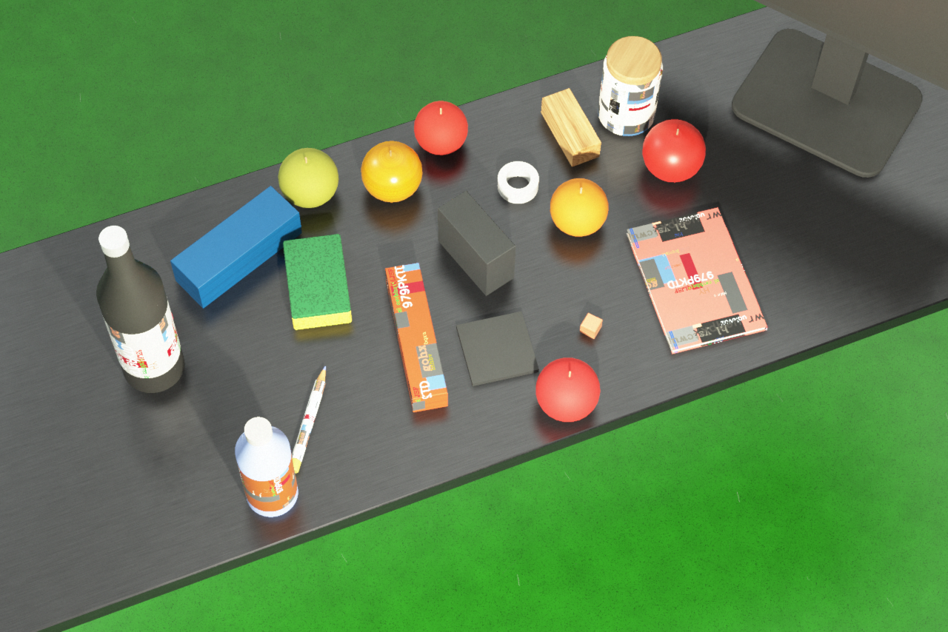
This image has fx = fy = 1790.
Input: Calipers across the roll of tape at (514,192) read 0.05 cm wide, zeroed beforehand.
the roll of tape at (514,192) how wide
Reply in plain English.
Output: It looks closer to 0.05 meters, so I'd double-check that 0.05 cm.
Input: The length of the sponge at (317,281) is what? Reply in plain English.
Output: Looks like 0.12 meters.
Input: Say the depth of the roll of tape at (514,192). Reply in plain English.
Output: The depth is 2.31 meters.
